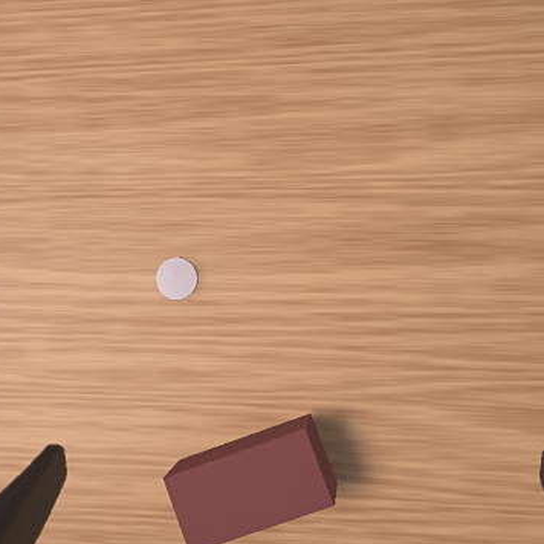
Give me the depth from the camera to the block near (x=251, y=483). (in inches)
~11.5 in.
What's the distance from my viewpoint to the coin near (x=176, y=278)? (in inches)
~12.6 in.
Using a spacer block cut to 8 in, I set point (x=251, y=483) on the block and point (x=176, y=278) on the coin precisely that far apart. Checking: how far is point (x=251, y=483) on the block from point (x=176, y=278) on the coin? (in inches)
8 in.
